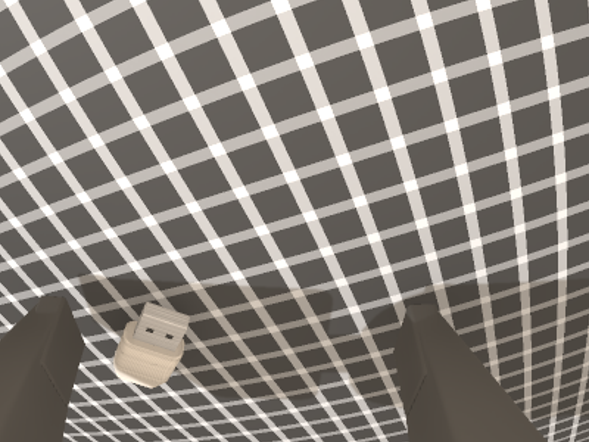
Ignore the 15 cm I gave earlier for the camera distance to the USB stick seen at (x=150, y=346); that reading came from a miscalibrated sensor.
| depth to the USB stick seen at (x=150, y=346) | 13 cm. |
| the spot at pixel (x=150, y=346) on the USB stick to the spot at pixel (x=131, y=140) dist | 6 cm. |
